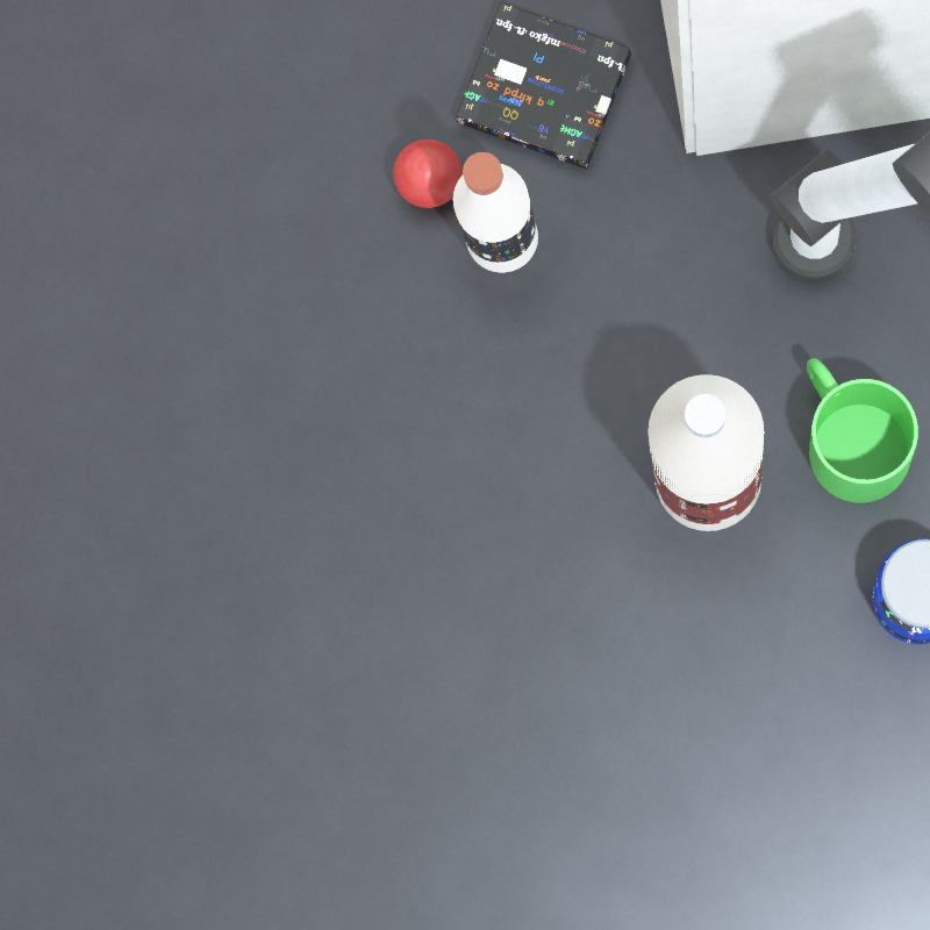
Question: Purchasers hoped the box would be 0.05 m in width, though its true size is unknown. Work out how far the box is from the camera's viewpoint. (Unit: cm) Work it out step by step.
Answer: Real size ≈ 11.7 cm
Edges: (478, 61), (609, 109)
Apparent size = √((609 − 478)² + (109 − 61)²) = 140 px
Focal length ≈ 3480 px
Depth = focal length × real size ÷ apparent size = 3480 × 11.7 ÷ 140 = 290.8 cm
